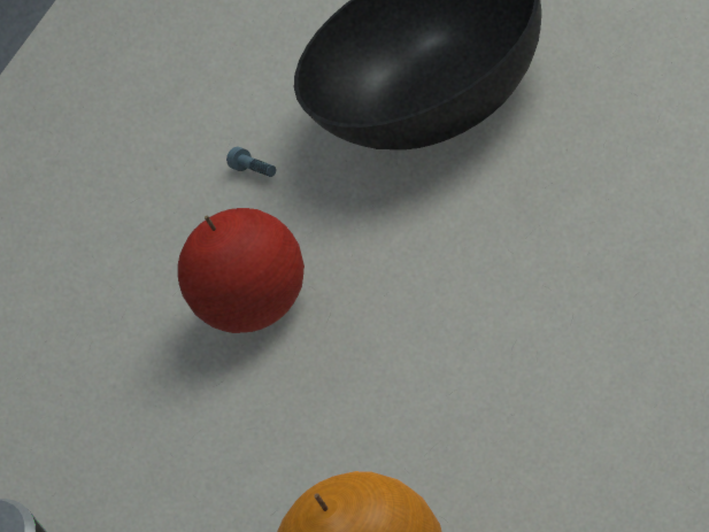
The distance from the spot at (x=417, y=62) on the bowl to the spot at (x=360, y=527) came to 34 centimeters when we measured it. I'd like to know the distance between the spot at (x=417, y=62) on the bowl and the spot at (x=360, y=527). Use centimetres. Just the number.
34
